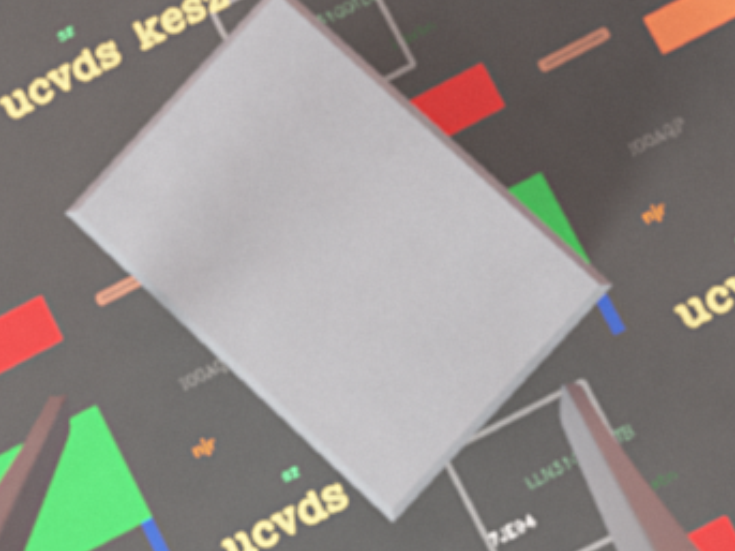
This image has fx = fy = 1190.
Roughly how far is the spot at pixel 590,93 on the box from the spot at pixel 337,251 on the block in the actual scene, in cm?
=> 7
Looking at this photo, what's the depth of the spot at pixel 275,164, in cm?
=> 17
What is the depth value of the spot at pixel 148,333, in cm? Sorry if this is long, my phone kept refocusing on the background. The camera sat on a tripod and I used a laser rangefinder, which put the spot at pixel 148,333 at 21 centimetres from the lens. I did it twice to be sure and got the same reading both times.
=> 21
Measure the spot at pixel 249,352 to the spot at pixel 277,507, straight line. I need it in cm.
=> 6
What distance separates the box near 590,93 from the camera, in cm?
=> 21
